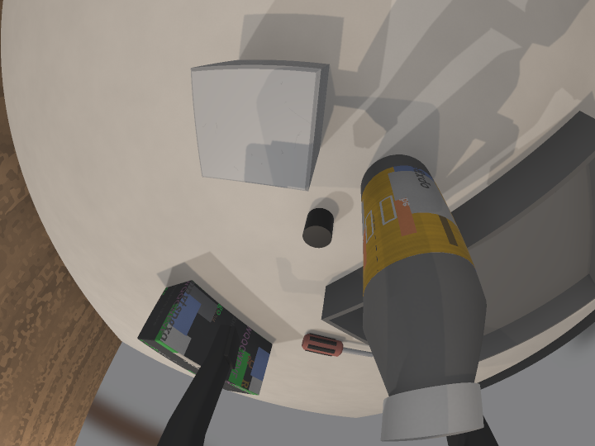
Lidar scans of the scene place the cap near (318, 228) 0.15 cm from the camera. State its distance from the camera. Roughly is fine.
About 0.15 m, going by the photo. Is 0.15 cm a typo?
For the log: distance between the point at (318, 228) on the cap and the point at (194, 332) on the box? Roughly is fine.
Around 0.18 m
